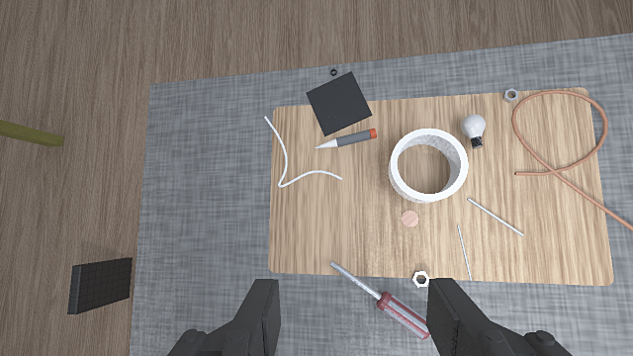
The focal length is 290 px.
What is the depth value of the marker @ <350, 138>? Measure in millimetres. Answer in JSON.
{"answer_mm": 422}

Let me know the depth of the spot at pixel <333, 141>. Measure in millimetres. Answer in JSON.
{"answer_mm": 427}

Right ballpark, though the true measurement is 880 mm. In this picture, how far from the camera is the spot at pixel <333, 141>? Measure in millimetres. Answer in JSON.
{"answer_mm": 880}

